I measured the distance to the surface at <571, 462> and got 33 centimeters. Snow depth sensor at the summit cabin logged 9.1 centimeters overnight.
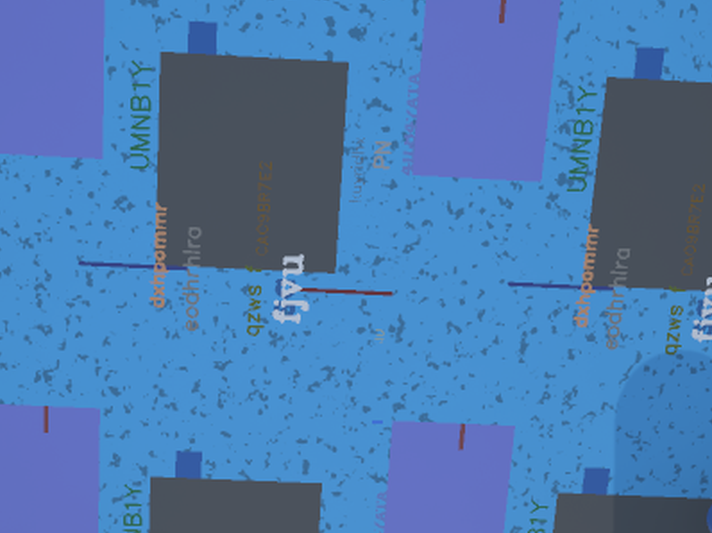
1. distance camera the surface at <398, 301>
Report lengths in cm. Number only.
31.1
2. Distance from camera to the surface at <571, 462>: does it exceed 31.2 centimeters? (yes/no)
Yes.
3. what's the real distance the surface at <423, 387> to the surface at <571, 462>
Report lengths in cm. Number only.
7
